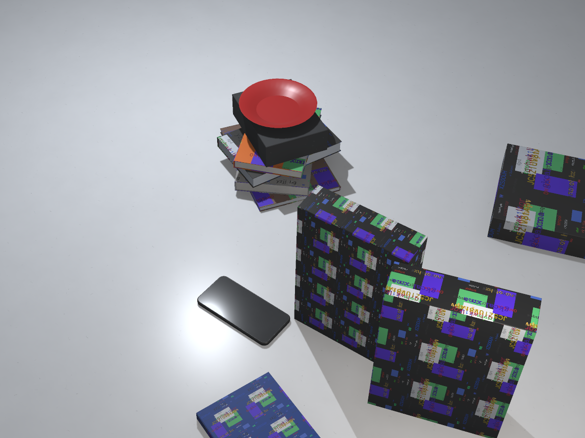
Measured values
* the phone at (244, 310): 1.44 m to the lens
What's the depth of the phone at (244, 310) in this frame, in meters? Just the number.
1.44
